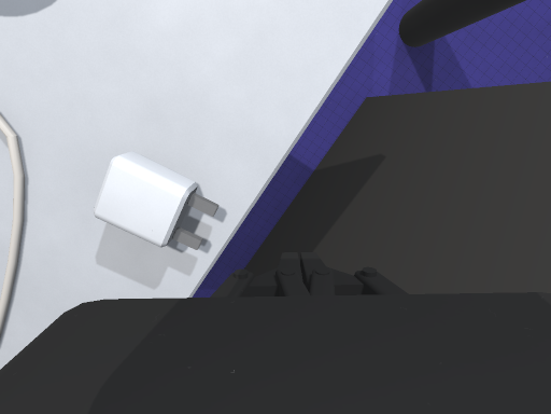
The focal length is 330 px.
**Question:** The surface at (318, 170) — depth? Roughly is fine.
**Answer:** 35 inches

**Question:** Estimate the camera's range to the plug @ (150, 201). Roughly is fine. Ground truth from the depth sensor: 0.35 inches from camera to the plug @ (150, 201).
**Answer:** Roughly 6 inches. The 0.35 inches figure must have the wrong number or unit.

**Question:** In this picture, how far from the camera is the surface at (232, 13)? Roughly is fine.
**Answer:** 6 inches

